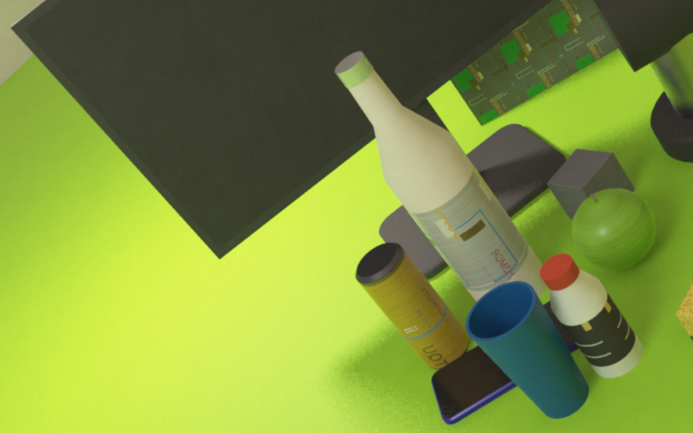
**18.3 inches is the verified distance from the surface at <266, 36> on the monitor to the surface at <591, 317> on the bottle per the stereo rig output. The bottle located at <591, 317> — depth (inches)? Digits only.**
34.5

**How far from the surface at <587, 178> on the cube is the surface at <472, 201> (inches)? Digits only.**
5.5

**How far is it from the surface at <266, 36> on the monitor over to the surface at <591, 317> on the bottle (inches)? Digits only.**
18.3

